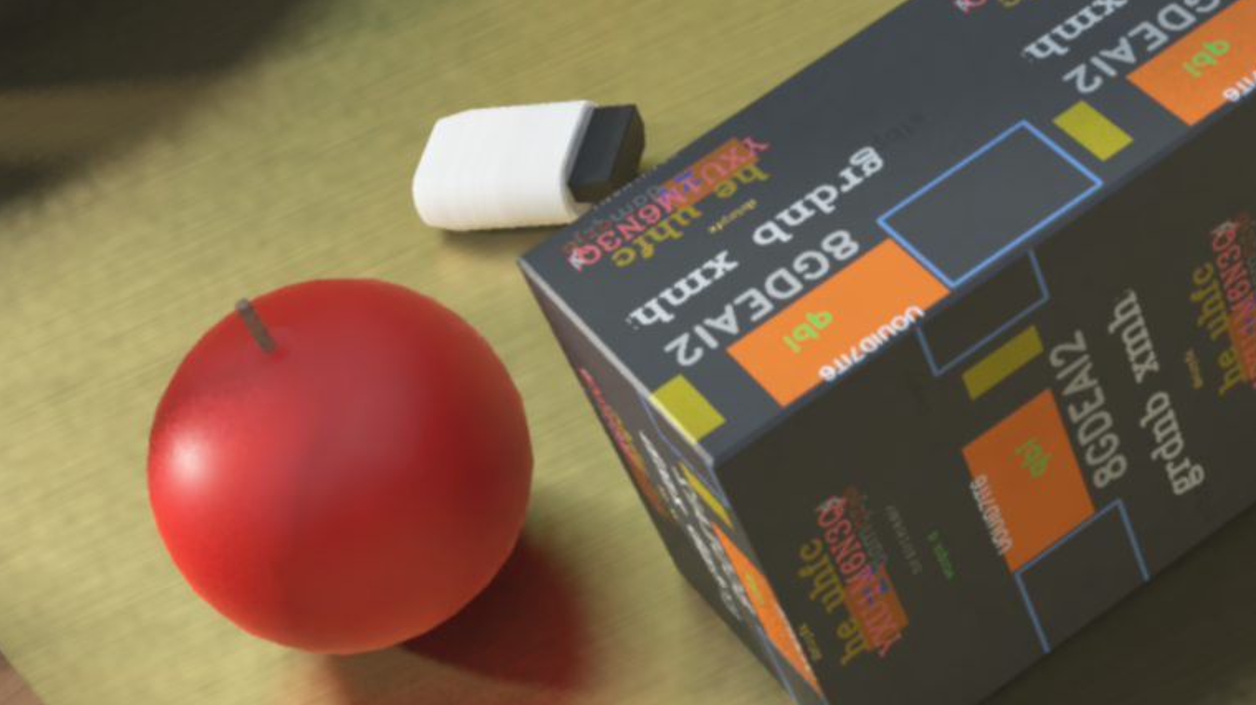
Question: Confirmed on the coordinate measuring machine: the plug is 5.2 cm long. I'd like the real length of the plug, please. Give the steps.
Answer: Physical span ~ 5.2 cm (as stated)
So the length is 5.2 cm.
